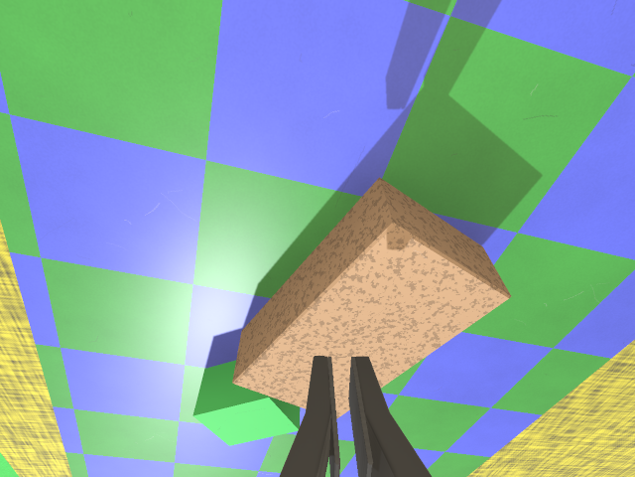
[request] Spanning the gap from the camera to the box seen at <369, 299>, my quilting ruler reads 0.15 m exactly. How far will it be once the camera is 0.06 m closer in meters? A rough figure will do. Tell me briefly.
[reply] Going by the figure you gave, it's 0.09 m.
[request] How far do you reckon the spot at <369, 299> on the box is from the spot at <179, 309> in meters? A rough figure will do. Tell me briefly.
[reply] 0.11 m
